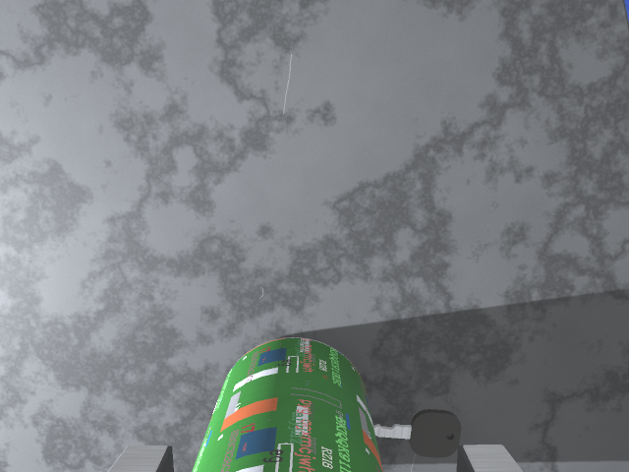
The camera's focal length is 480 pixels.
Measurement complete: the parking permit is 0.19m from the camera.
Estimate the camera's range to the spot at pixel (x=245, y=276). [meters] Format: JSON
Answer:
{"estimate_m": 0.234}
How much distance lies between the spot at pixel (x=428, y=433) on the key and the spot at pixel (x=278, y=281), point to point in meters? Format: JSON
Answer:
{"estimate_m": 0.11}
